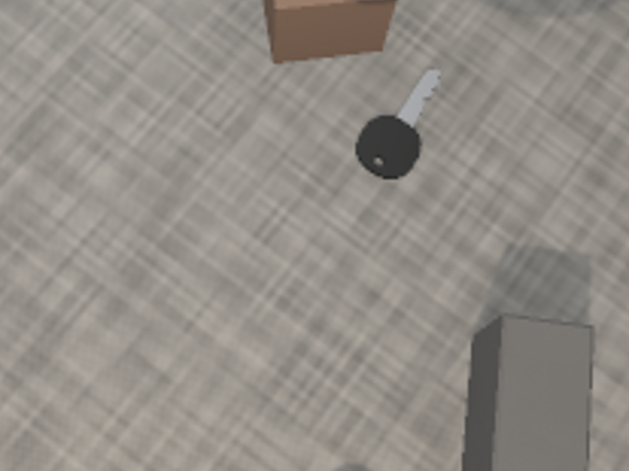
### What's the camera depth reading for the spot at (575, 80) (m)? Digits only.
0.4

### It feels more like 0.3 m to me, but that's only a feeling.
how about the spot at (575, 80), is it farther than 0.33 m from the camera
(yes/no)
yes

